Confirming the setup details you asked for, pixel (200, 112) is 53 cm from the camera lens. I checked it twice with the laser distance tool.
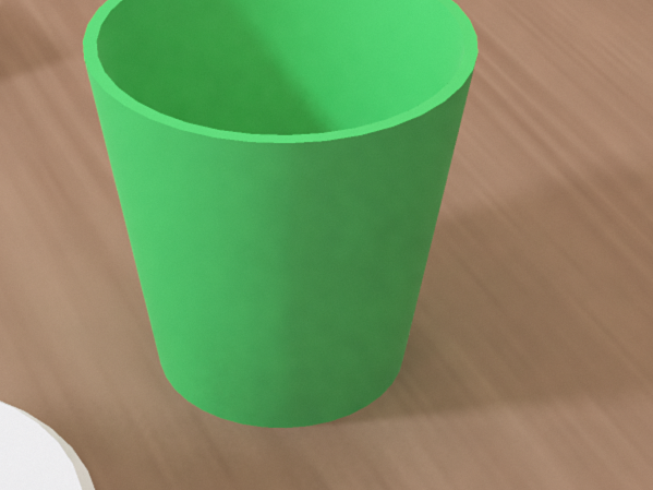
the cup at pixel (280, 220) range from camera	45 cm.
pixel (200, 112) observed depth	53 cm.
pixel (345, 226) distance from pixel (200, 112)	9 cm.
